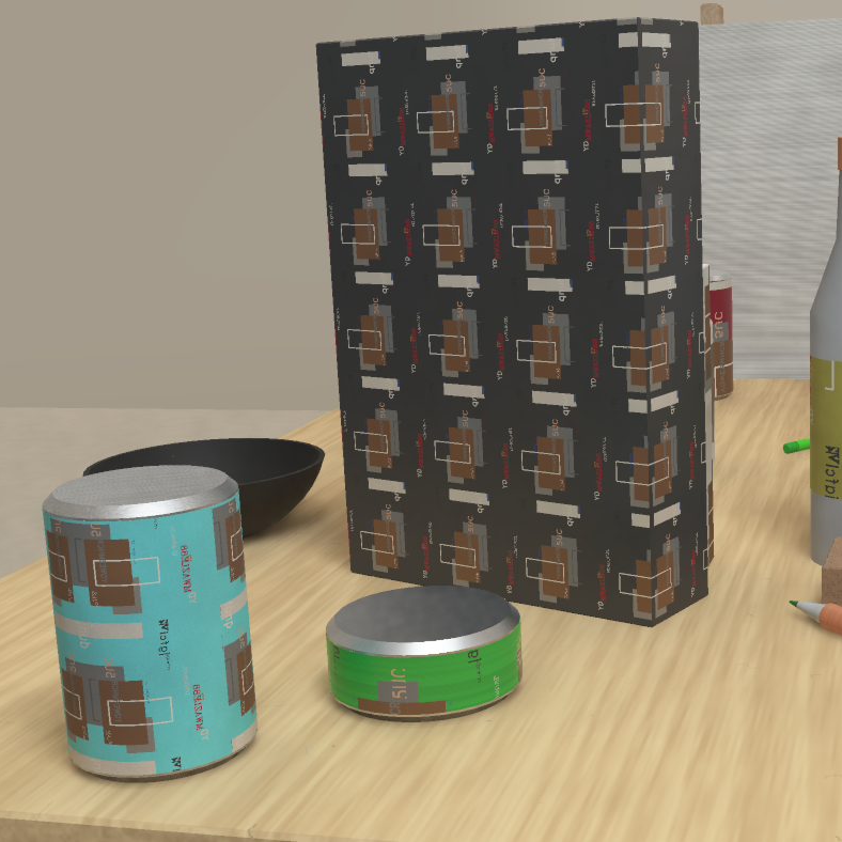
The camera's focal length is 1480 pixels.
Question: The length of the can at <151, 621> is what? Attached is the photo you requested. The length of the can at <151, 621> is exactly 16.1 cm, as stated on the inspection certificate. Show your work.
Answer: Physical span ~ 16.1 cm, as given
Answer: 16.1 cm
